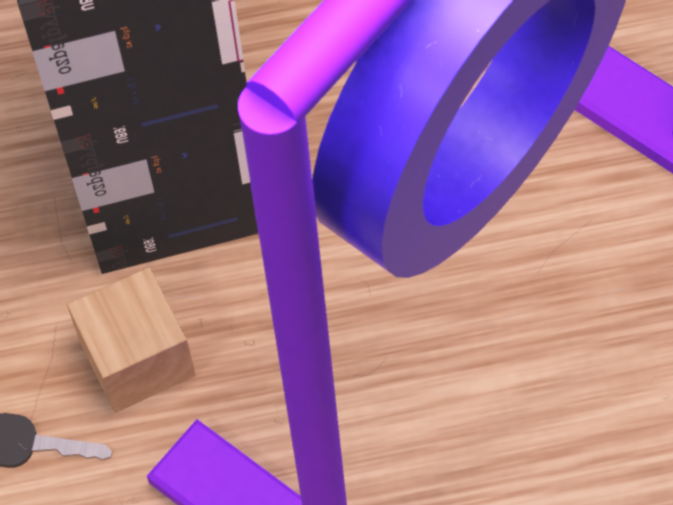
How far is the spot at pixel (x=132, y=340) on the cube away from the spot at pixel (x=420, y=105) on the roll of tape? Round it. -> Around 32 centimetres.
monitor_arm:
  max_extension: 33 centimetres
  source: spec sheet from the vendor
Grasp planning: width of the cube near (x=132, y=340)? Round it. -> 4 centimetres
